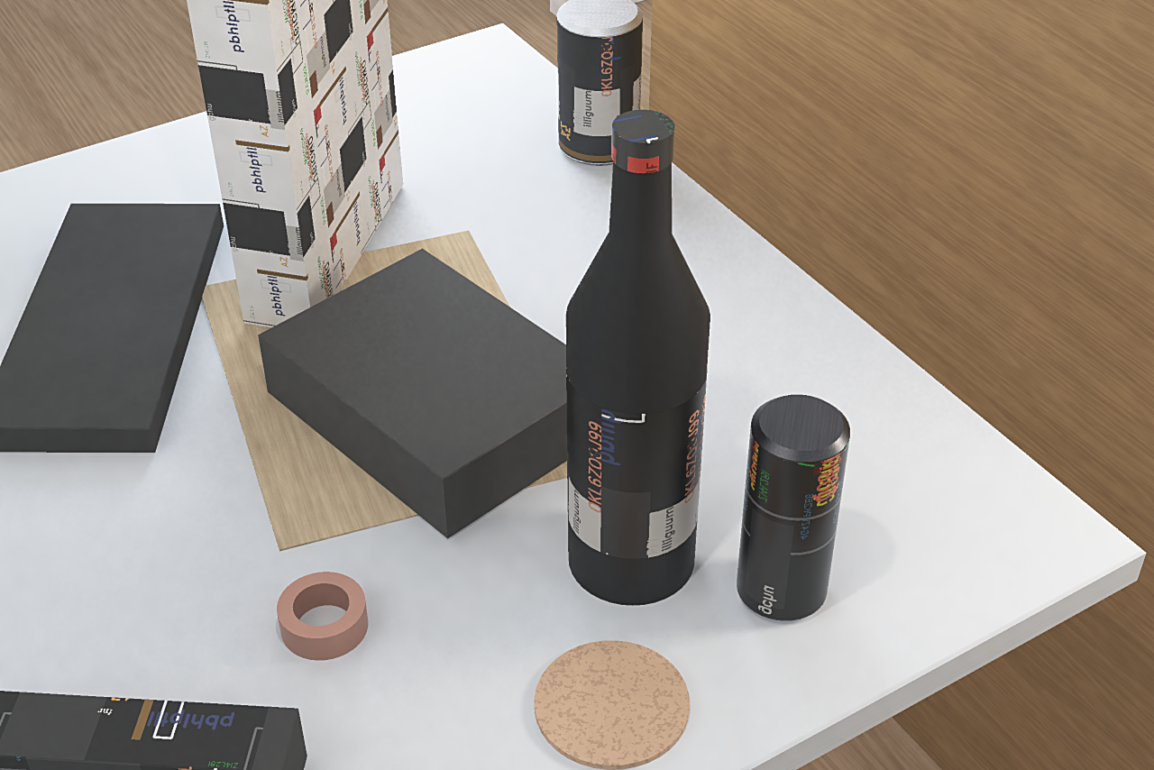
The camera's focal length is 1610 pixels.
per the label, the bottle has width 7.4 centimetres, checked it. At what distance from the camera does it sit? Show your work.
Physical span = 7.4 cm (from the question)
Edges: (566, 357), (707, 357)
Span in pixels = 707 - 566 = 141 px
Depth = focal length · physical span / span in pixels = 1610 · 7.4 / 141 = 84.5 cm
